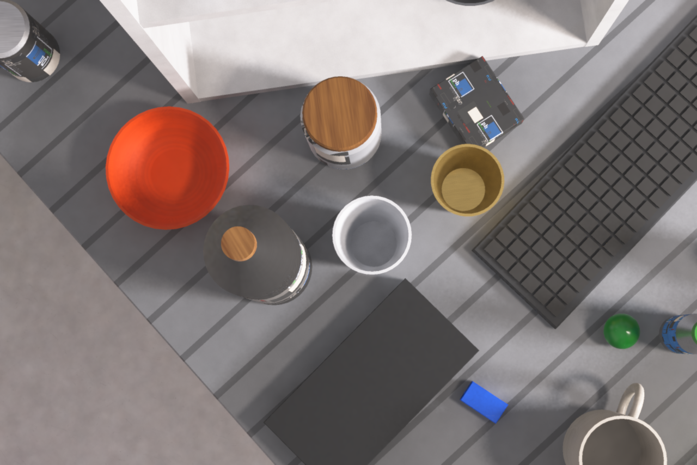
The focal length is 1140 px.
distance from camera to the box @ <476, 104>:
1.296 m
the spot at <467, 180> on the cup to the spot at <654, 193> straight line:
0.212 m
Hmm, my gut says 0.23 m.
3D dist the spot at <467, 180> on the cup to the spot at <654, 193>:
0.212 m
